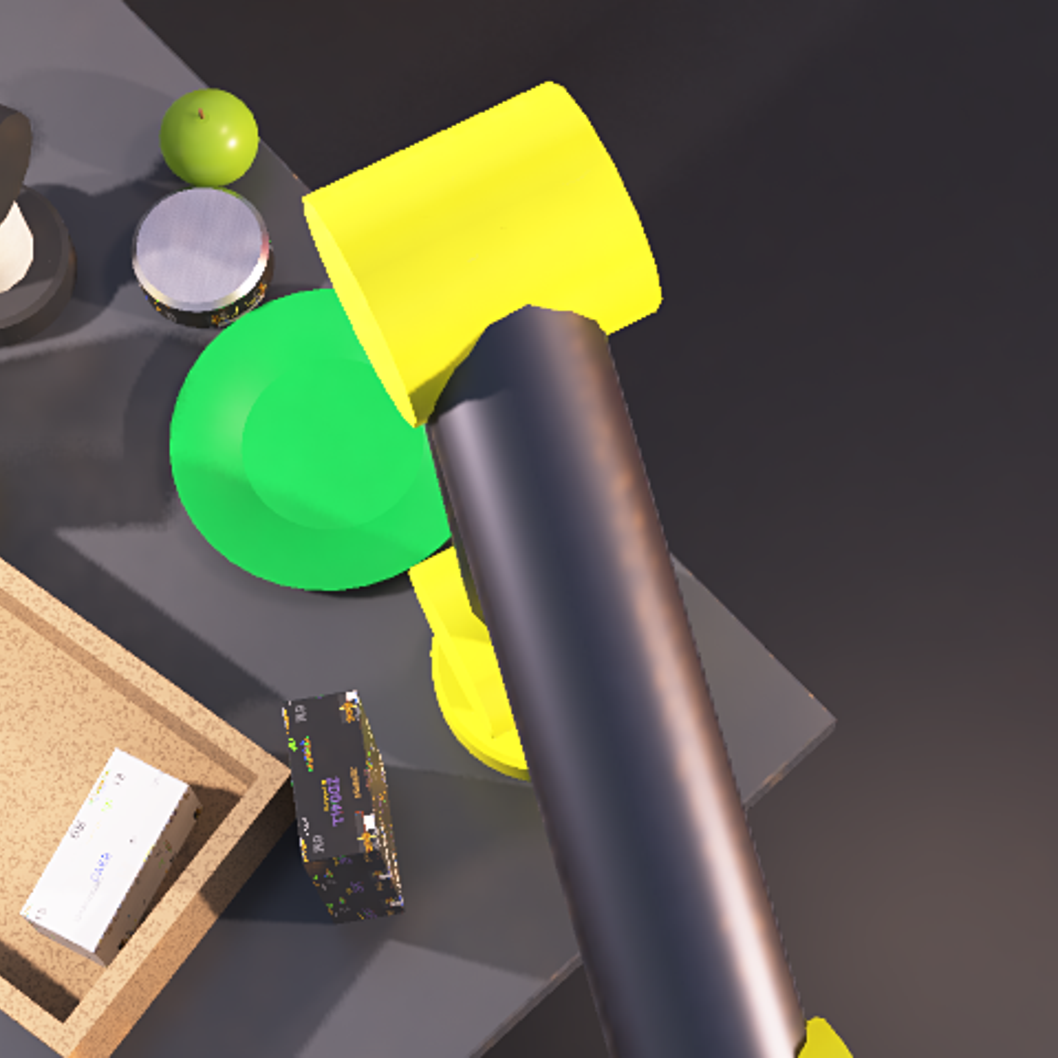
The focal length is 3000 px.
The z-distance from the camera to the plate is 1.83 m.
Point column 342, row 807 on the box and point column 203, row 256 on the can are 0.41 m apart.
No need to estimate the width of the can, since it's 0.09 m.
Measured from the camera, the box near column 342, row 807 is 1.72 m away.
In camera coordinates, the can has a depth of 1.98 m.
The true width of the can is 0.09 m.
